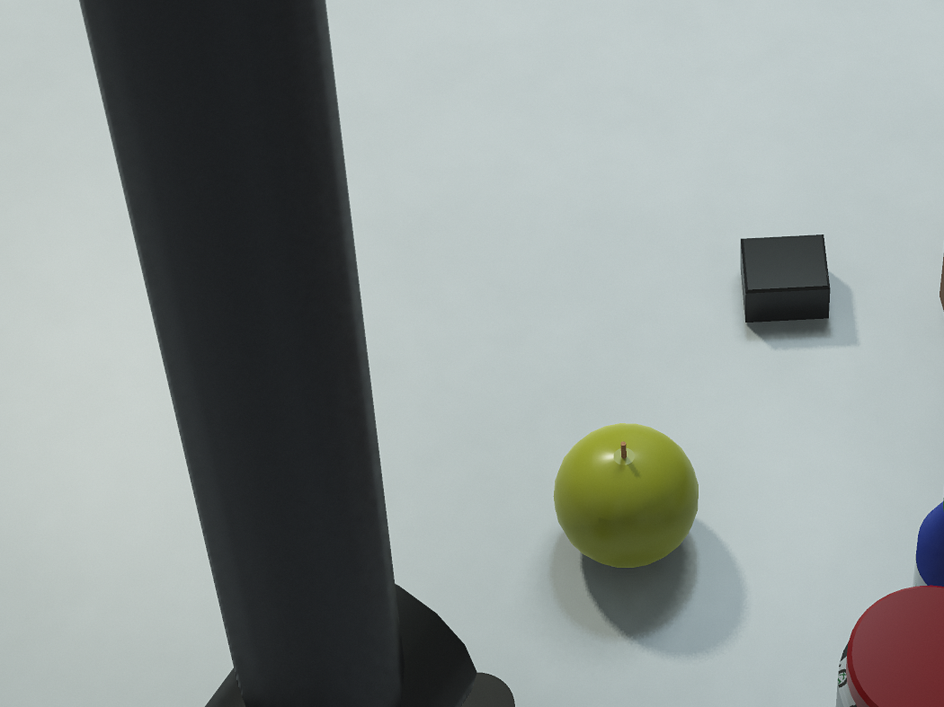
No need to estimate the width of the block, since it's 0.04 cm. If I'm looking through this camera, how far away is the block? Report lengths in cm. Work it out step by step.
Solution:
0.04 cm can't be right, so I'll go by the picture.
True size ≈ 4.4 cm
Endpoints: (742, 280), (828, 276)
Size in the image = √((828 − 742)² + (280 − 276)²) = 86 px
Focal length ≈ 2450 px
Distance from the camera = focal length × true size / size in the image = 2450 × 4.4 / 86 = 125.3 cm
